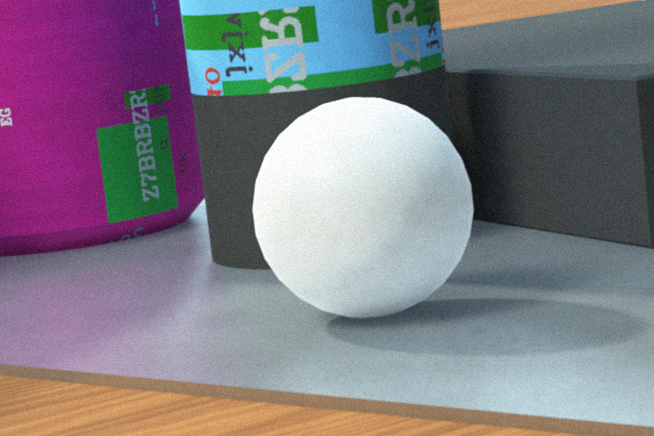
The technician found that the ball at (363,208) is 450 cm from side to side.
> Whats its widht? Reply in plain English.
About 4.2 cm, going by the photo. Is 450 cm a typo?
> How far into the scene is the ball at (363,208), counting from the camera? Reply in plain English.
I'd estimate 40.4 cm.
